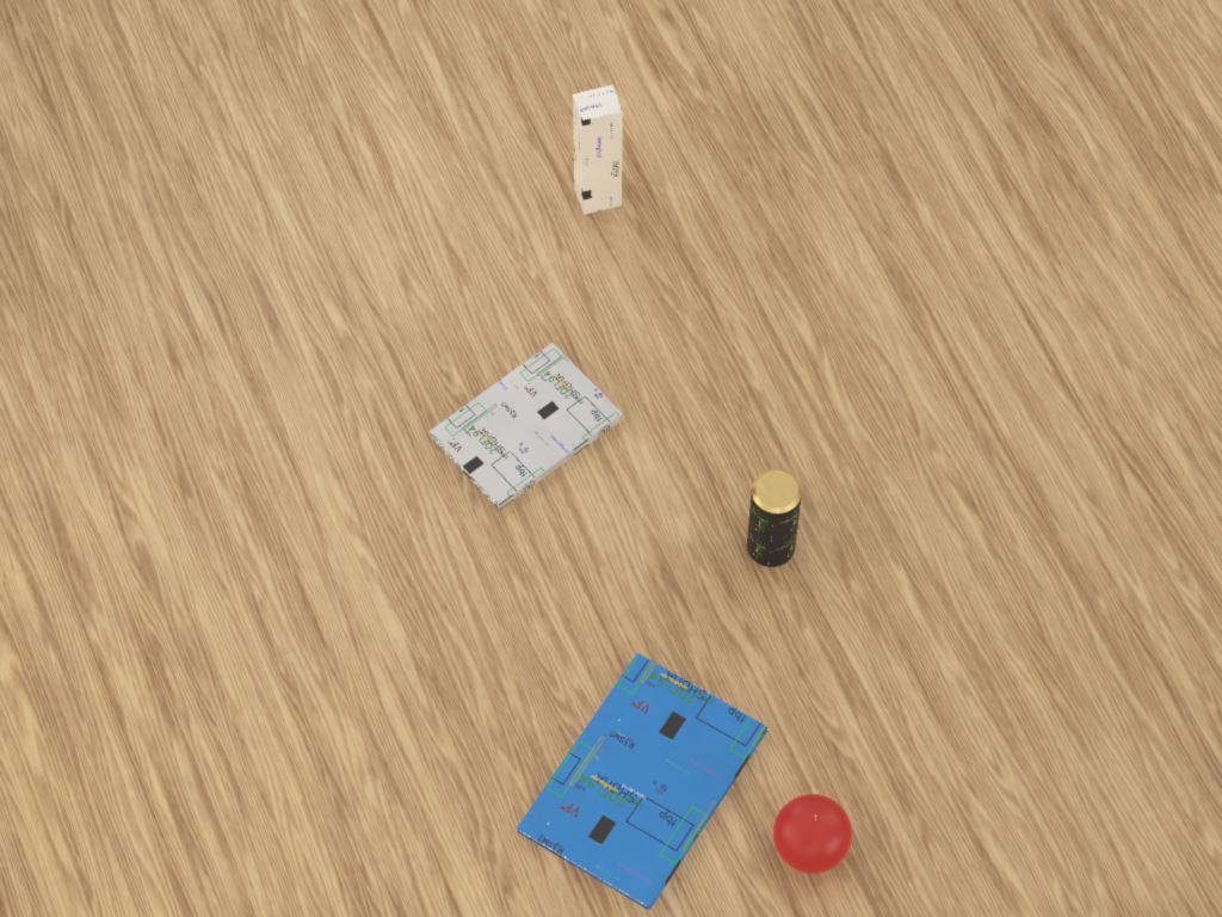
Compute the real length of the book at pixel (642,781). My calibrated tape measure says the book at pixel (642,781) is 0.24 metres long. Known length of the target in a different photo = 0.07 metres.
0.24 metres
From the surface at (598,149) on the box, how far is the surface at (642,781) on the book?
around 0.75 metres
